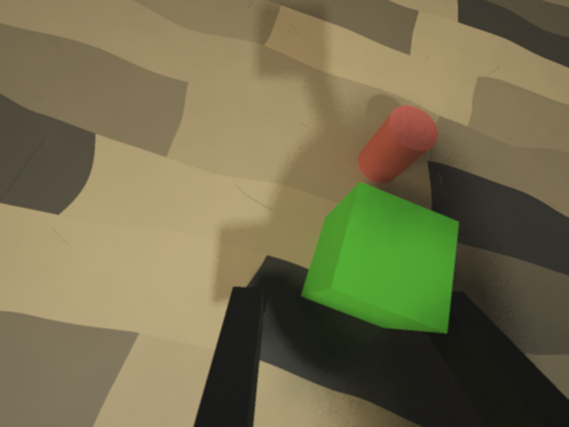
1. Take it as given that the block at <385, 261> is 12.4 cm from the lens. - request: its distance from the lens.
The answer is 12.4 cm.
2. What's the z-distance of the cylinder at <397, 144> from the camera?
16.3 cm.
